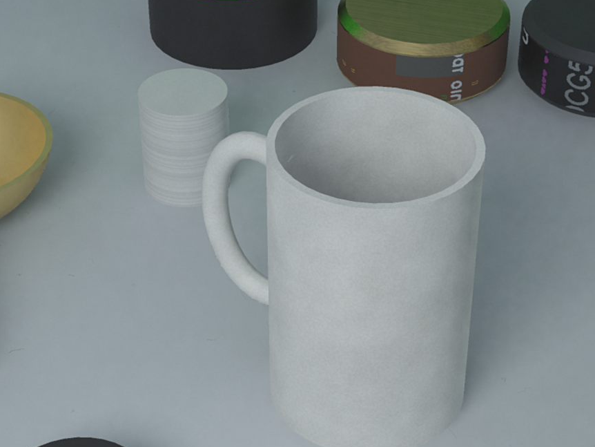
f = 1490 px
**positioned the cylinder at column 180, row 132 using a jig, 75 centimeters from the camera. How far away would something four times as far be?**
300 centimeters

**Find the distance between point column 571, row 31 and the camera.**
84 centimeters

